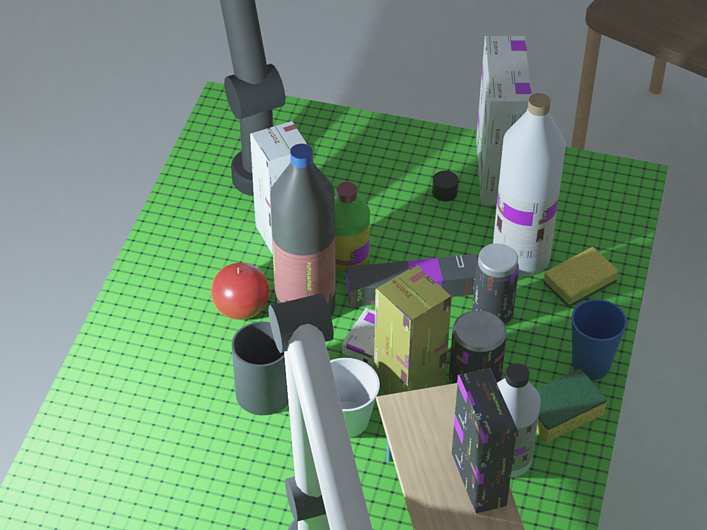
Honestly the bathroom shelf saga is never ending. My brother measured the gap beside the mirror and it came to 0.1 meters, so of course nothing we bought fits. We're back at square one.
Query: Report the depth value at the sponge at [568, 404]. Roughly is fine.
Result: 2.2 meters
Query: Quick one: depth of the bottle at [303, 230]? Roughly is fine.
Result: 2.1 meters
